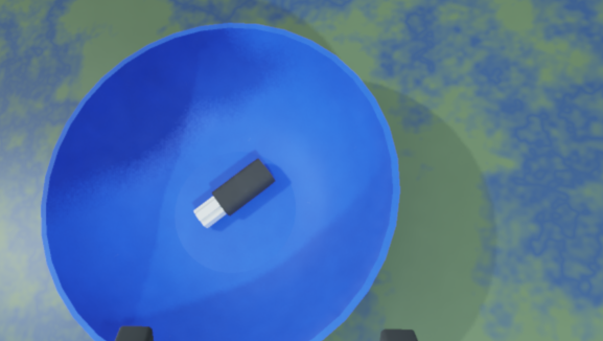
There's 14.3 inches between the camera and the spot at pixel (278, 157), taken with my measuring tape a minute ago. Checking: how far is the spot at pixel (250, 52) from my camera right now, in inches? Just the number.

13.5

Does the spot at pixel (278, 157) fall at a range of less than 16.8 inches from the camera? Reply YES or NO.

YES

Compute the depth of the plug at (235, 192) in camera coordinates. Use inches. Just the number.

13.5

